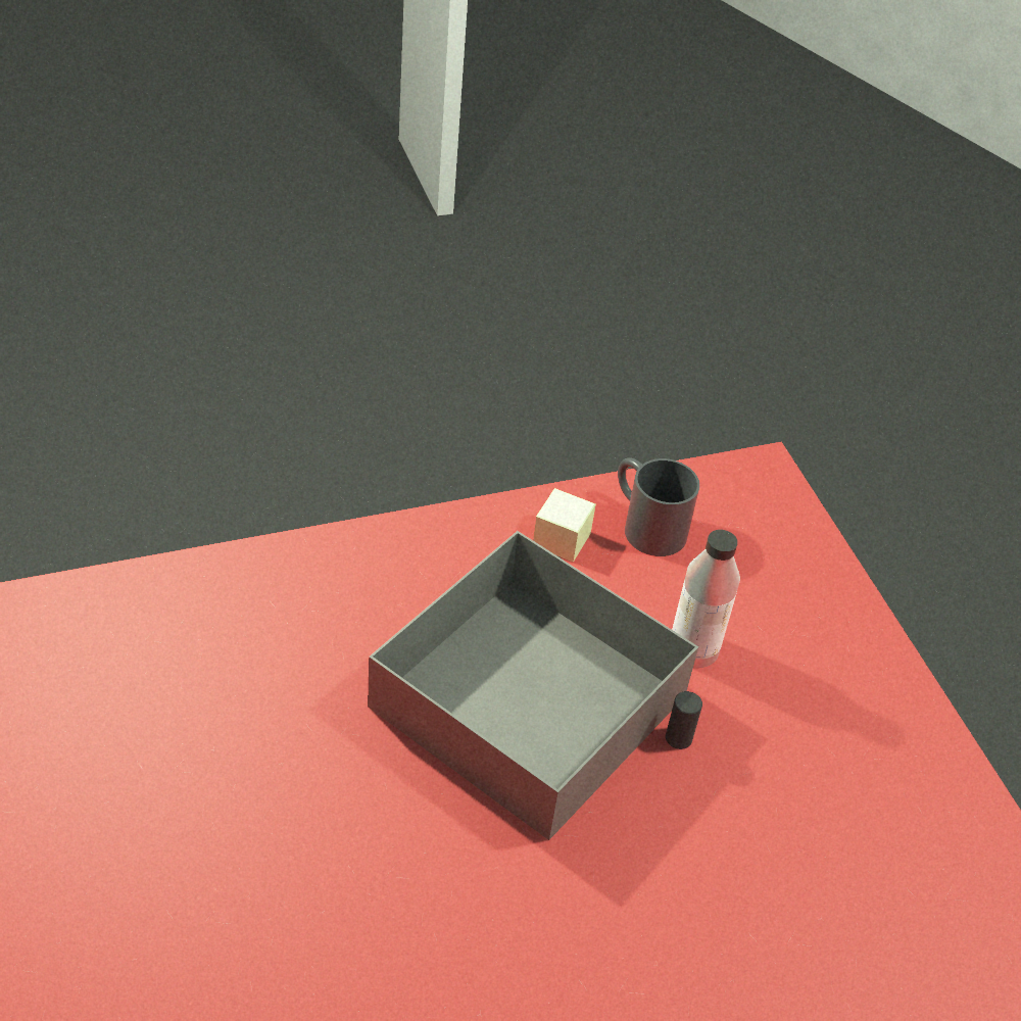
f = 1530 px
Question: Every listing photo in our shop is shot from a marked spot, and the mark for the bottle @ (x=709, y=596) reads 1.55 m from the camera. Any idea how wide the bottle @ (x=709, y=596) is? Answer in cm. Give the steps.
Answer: Distance ~ 155.0 cm (your figure)
Opposite edges: (682, 591), (732, 604)
Apparent size = sqrt((732 - 682)**2 + (604 - 591)**2) = 52 px
Physical size = distance * apparent size / focal length = 155.0 * 52 / 1530 = 5.3 cm
